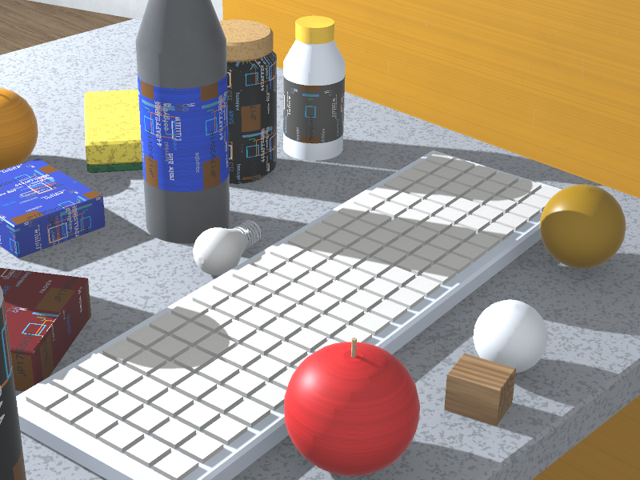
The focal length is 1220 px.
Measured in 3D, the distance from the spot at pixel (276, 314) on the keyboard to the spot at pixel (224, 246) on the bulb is 75 mm.
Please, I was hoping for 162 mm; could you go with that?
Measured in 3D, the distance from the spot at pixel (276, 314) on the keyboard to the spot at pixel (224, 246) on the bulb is 75 mm.
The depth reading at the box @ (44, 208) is 837 mm.
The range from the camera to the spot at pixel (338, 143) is 980 mm.
